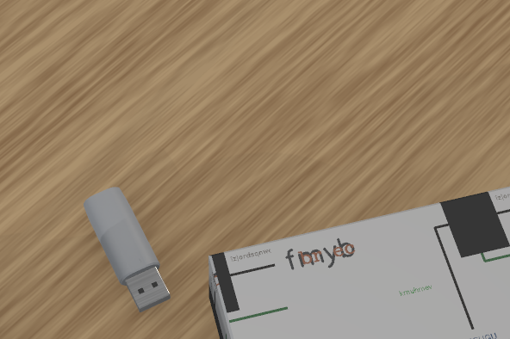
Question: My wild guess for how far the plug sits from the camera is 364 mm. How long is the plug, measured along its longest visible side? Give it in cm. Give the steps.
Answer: Depth ≈ 37.2 cm
Edges: (99, 193), (155, 304)
Apparent size = √((155 - 99)² + (304 - 193)²) = 124 px
Focal length ≈ 1050 px
Physical size = depth · apparent size / focal length = 37.2 · 124 / 1050 = 4.4 cm
